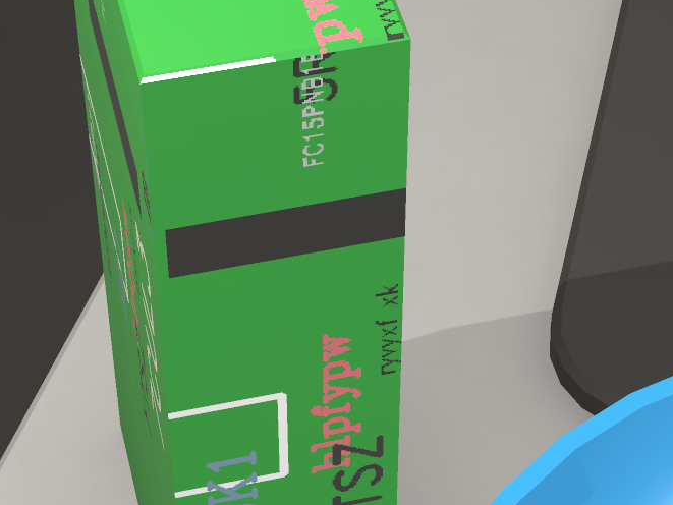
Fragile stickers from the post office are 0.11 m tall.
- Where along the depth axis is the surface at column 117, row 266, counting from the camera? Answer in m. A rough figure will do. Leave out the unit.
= 0.43
